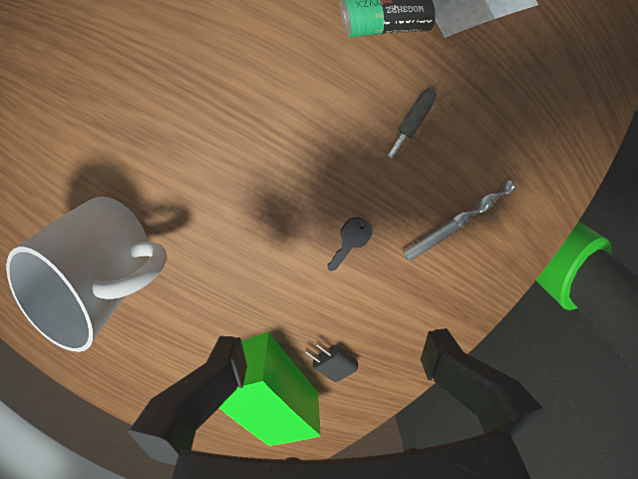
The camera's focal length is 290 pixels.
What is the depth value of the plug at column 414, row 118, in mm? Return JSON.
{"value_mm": 162}

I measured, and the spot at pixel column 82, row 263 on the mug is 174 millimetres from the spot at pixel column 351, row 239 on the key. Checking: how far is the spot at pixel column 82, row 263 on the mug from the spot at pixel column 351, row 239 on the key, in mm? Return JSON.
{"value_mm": 174}

